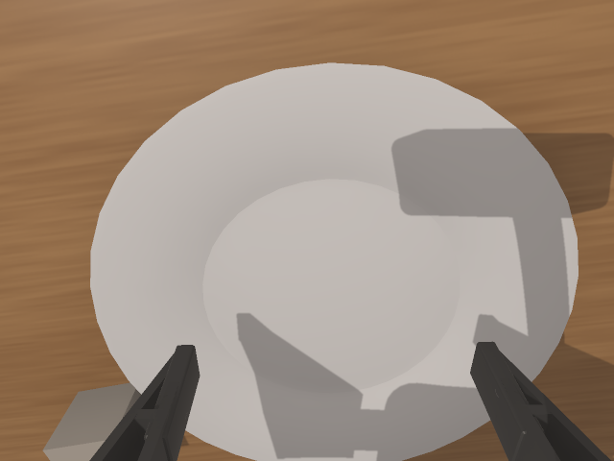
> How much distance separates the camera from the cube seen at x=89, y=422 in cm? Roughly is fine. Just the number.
19
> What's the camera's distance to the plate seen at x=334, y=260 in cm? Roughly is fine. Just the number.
18
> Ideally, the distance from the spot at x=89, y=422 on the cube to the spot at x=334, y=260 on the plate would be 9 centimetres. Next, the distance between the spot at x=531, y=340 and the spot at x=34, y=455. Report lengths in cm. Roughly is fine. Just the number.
26
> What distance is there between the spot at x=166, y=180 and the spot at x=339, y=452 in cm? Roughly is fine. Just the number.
15
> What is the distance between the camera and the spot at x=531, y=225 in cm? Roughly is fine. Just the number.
16
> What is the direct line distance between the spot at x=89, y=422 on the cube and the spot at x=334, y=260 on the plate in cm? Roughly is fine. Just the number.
13
